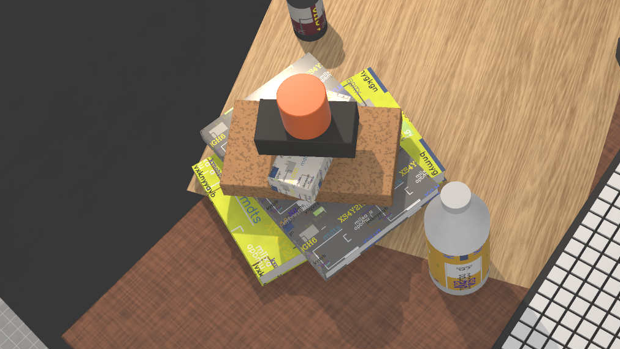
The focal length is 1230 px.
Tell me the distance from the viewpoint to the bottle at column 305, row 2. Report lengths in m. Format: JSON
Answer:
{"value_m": 1.47}
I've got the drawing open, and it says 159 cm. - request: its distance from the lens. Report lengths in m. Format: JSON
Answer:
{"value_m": 1.59}
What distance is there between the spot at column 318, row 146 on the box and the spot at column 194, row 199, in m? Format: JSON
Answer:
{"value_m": 0.9}
